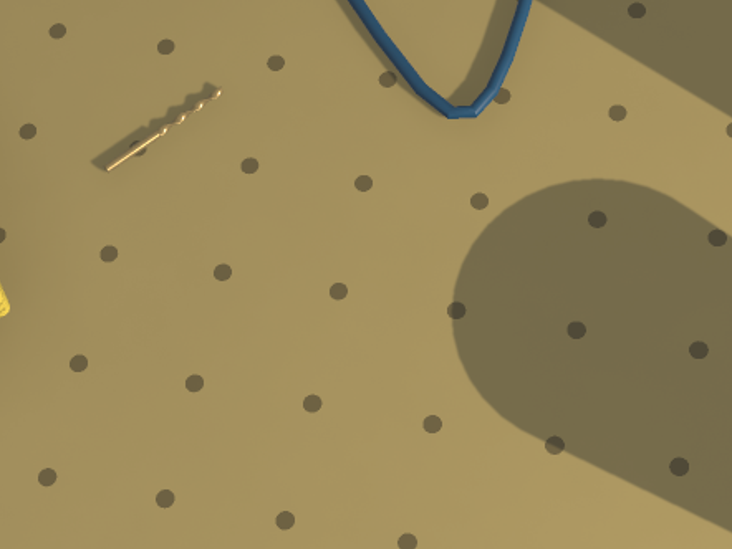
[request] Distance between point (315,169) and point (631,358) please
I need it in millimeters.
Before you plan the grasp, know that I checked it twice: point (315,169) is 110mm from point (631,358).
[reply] 110mm
